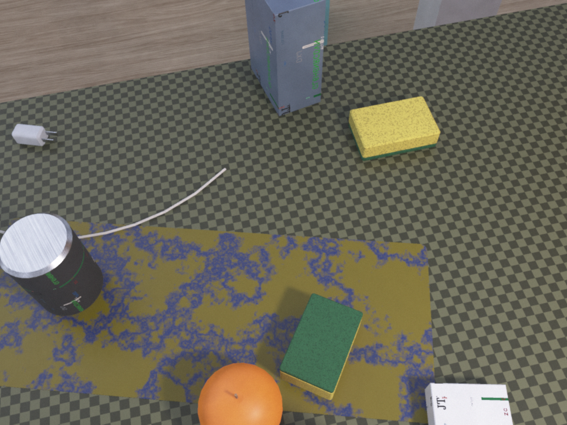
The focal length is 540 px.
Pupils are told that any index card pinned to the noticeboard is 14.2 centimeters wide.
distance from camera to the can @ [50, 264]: 52.2 centimeters
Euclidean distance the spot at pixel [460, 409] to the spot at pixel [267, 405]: 18.7 centimeters
